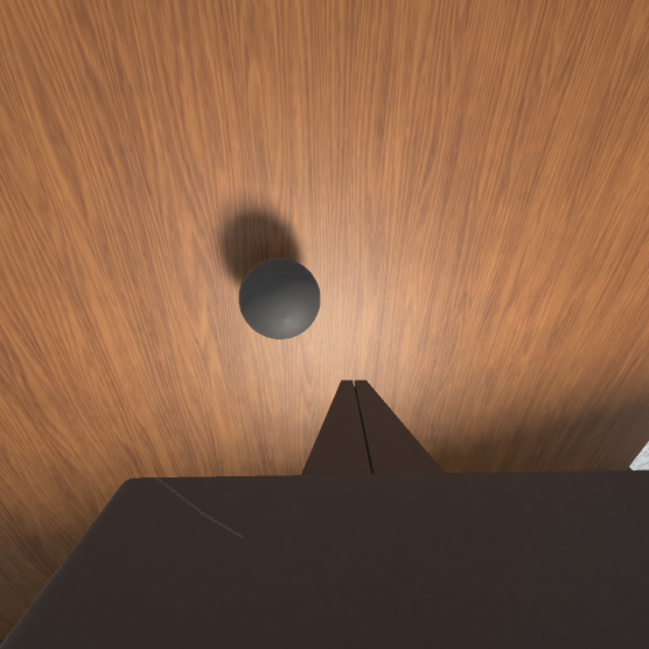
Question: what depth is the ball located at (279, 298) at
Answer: The ball located at (279, 298) has a depth from the camera of 26.4 cm.

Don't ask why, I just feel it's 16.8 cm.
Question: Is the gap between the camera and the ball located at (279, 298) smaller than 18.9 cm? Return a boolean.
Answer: False

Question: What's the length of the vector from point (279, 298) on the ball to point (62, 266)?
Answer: Straight-line distance, point (279, 298) on the ball to point (62, 266): 16.8 cm.

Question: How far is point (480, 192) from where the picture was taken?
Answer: The scene depth at point (480, 192) is 32.7 cm.

